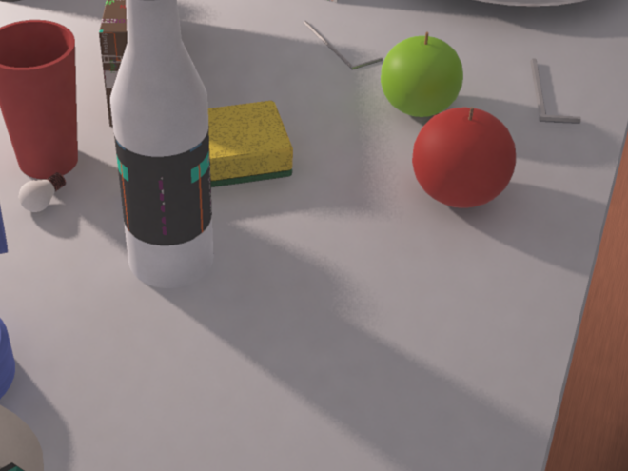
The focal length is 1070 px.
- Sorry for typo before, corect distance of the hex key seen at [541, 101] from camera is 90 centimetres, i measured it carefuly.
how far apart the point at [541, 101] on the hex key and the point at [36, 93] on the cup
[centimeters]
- I get 41.4 cm.
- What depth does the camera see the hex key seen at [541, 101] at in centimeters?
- That's 90 cm.
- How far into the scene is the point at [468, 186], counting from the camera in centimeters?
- 76.3 cm.
